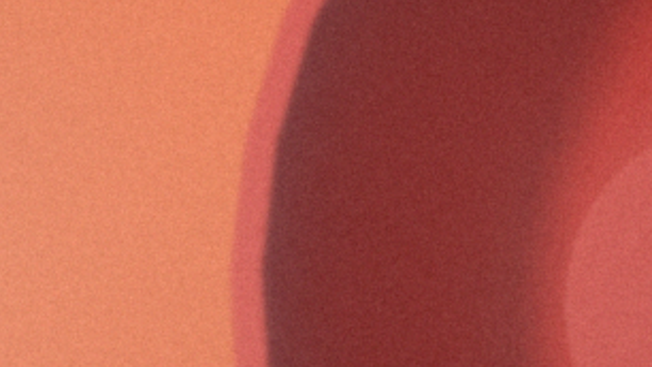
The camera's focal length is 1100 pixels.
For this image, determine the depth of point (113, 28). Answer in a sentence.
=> The distance from the camera to point (113, 28) is 18.1 cm.
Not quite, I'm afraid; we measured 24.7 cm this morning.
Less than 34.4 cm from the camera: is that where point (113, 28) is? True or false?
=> True
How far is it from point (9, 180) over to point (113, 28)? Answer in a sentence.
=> The direct distance between point (9, 180) and point (113, 28) works out to 3.9 cm.
